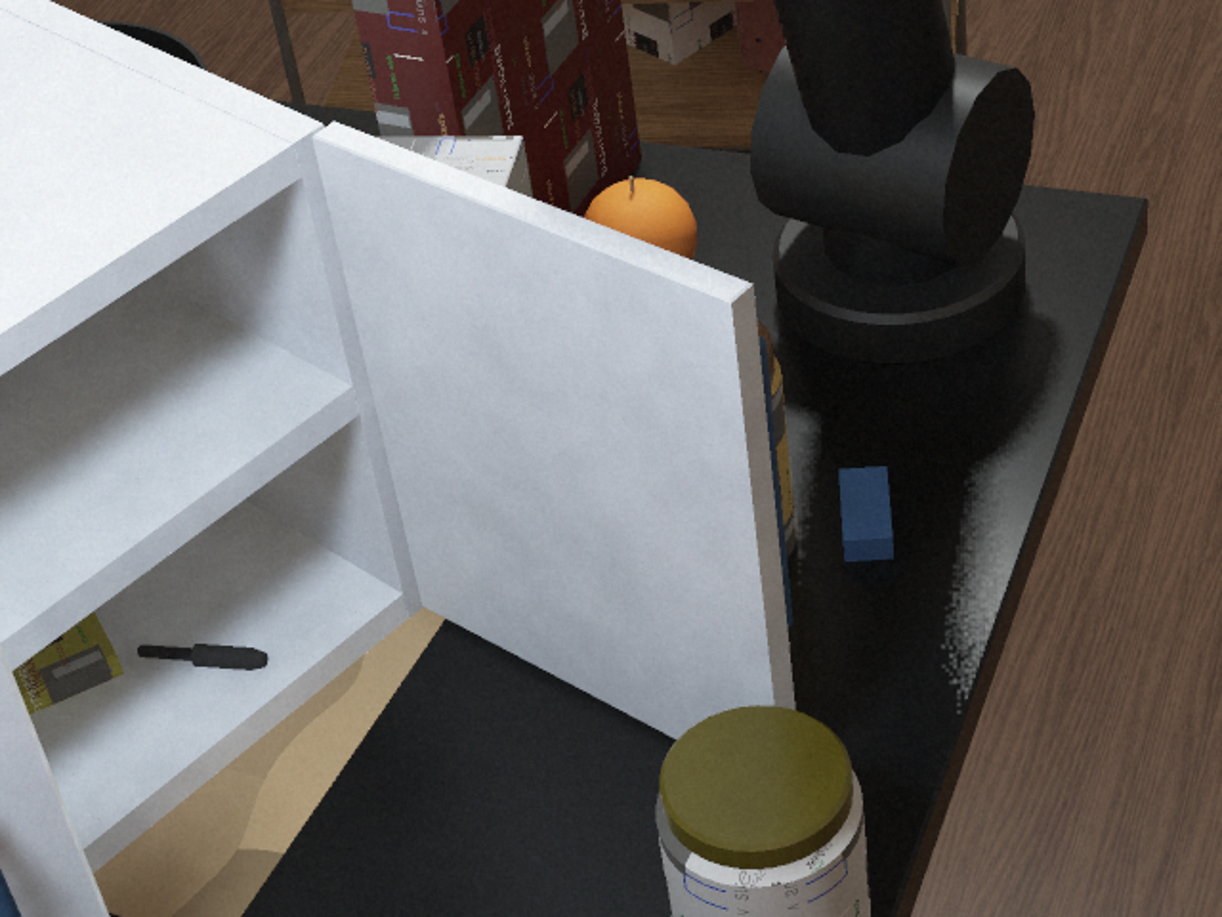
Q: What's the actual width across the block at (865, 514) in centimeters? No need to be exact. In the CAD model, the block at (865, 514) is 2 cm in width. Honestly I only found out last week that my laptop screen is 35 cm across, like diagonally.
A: 2
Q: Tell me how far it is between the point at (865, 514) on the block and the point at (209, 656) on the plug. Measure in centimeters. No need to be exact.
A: 29
